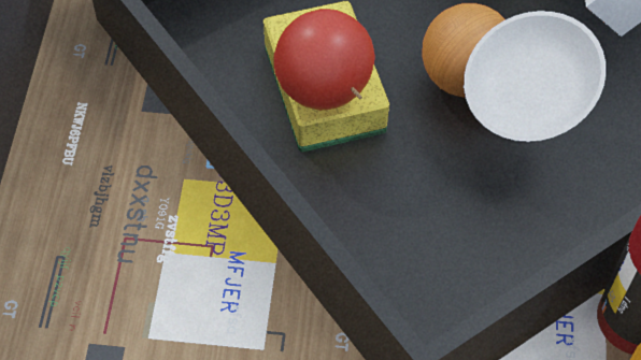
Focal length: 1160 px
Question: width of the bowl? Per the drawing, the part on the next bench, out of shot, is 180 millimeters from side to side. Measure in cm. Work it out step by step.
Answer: Distance from the camera ≈ 78.1 cm
Opposite edges: (465, 76), (604, 76)
Apparent size = 604 - 465 = 139 px
Actual size = distance from the camera · apparent size / focal length = 78.1 · 139 / 1160 = 9.4 cm
